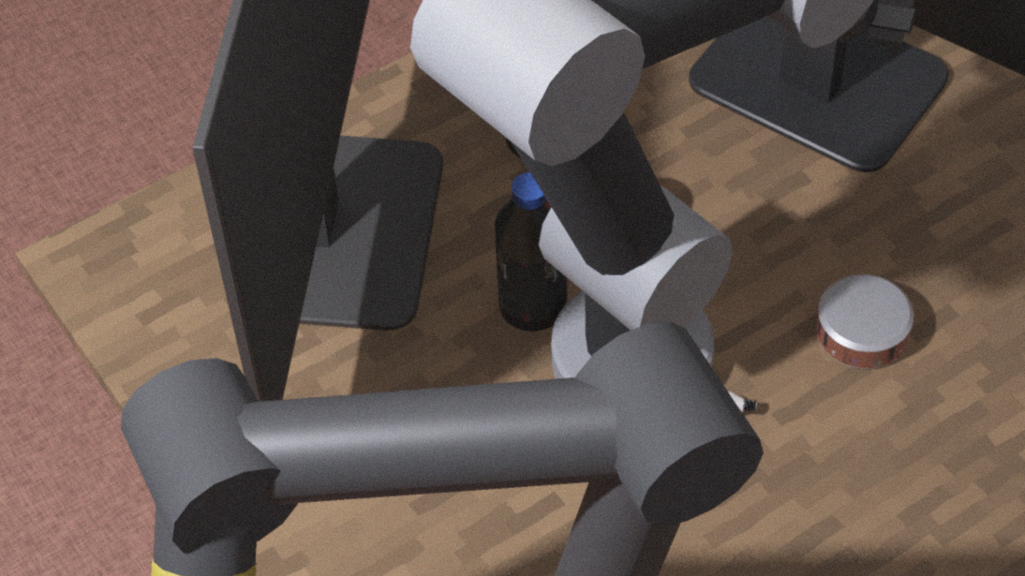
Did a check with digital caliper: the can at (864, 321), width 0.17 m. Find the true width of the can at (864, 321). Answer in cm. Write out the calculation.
True size = 17.0 cm (your figure)
No estimate is needed, so the answer is 17.0 cm.
